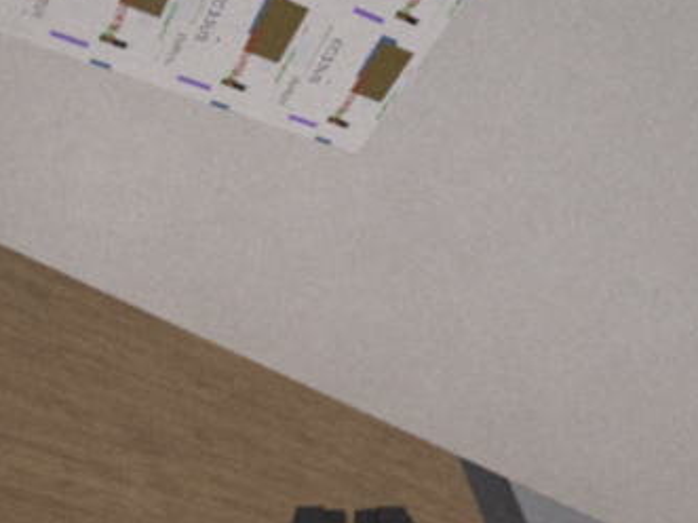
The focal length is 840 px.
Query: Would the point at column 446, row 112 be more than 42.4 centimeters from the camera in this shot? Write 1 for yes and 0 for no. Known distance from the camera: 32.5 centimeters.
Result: 0
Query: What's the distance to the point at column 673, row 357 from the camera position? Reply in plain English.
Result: Depth: 49.7 centimeters.
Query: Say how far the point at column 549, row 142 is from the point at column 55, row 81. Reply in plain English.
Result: Straight line: 19.1 centimeters.
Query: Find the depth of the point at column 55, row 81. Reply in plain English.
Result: 27 centimeters from the camera.
